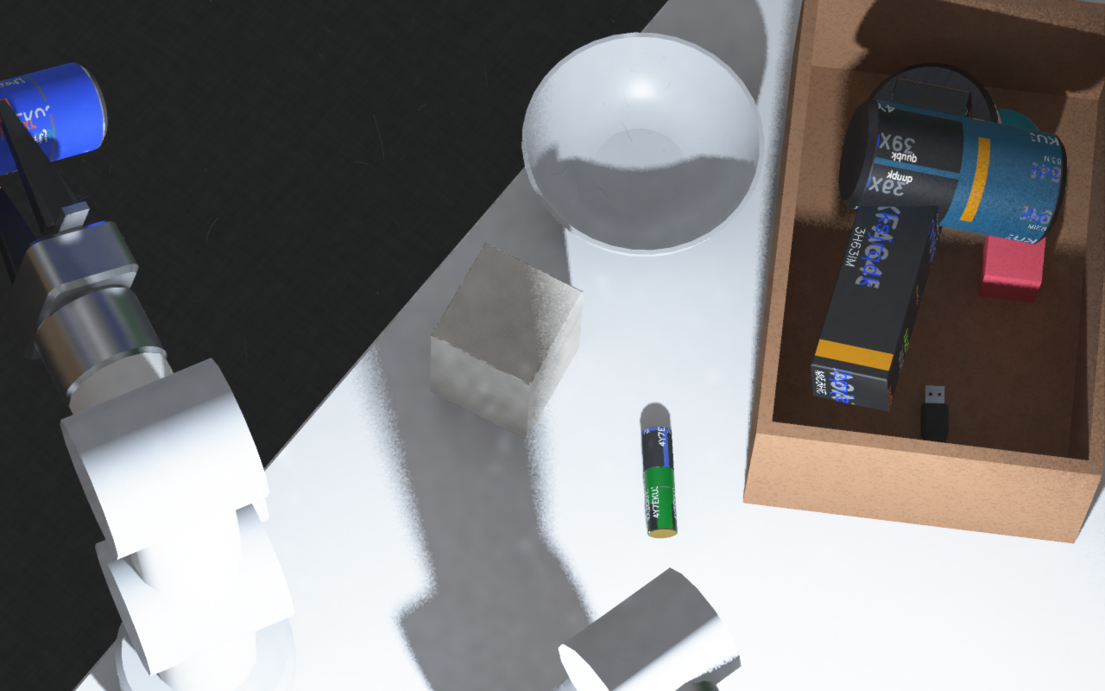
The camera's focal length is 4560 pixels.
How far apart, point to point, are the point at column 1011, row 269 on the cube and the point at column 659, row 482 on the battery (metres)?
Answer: 0.25 m
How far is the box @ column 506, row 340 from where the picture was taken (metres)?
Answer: 2.67 m
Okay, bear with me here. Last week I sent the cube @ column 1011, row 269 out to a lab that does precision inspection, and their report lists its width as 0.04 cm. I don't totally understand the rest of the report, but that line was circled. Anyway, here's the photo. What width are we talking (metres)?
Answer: 0.04 cm can't be right. It looks like about 0.04 m.
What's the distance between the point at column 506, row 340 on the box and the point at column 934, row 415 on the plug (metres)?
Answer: 0.27 m
